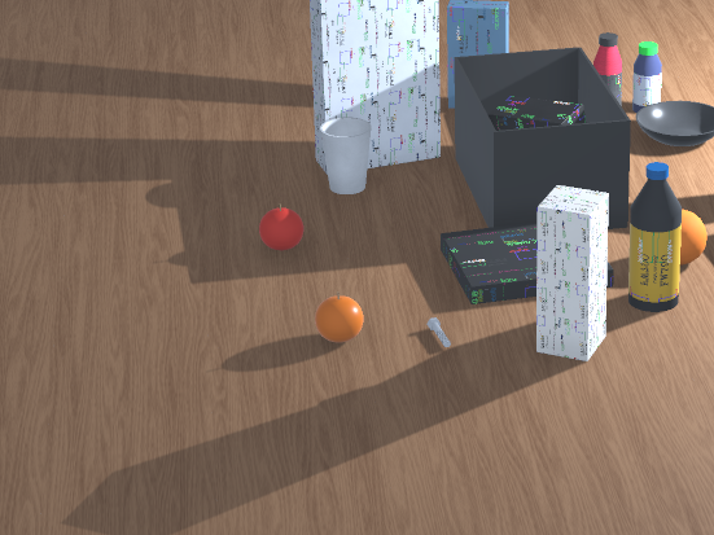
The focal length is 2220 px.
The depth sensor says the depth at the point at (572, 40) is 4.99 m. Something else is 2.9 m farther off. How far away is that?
7.89 m
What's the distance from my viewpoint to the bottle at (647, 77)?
4.56 m
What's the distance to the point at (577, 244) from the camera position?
3.58 m
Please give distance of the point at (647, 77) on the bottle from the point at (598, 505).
1.5 m
